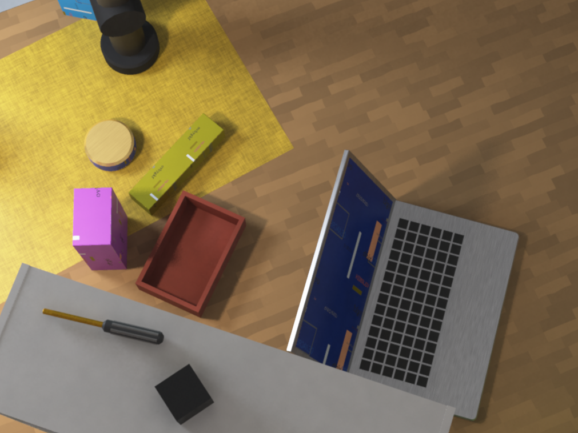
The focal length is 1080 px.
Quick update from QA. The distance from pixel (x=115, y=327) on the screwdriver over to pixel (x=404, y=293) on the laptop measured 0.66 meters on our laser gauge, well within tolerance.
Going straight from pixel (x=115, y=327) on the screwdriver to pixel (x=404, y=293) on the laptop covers 0.66 meters.
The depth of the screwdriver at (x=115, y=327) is 0.955 meters.
